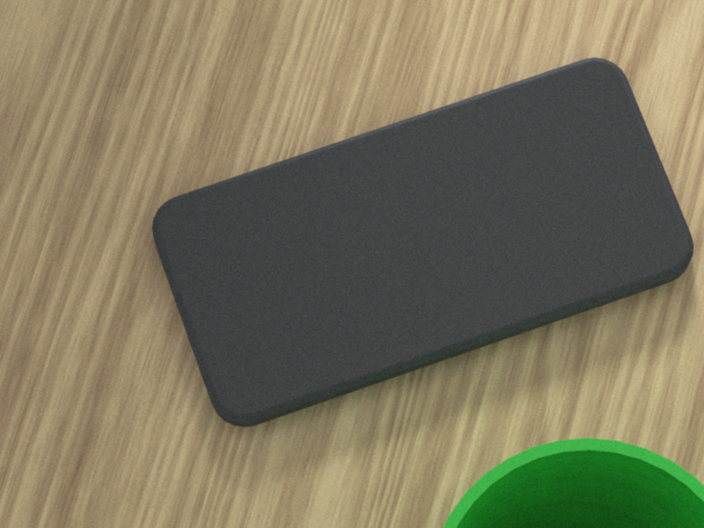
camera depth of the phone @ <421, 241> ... 0.871 m
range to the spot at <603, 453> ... 0.758 m
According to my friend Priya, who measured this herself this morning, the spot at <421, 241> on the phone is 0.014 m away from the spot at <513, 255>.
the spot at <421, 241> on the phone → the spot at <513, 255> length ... 0.014 m
